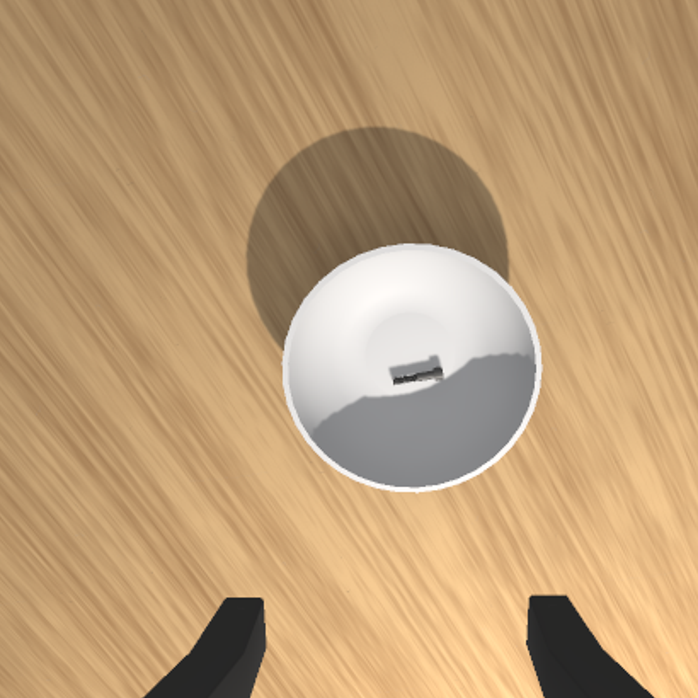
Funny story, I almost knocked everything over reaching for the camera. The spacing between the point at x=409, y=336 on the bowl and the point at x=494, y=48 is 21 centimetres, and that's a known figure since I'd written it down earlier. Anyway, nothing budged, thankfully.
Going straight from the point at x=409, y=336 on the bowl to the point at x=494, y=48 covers 21 centimetres.
